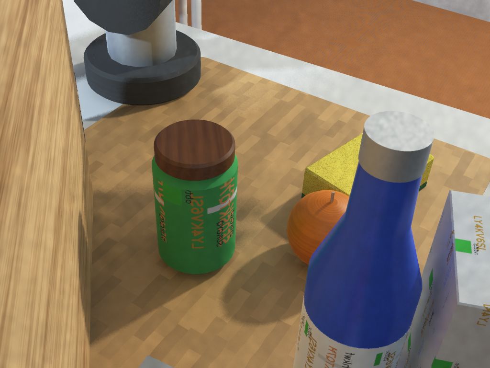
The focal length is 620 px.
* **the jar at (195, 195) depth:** 17.5 in
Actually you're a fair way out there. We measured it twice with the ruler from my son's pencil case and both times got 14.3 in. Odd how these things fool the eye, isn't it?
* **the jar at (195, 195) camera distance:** 14.3 in
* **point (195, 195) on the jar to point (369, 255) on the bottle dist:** 5.8 in
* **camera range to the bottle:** 9.4 in
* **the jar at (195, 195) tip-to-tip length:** 4 in
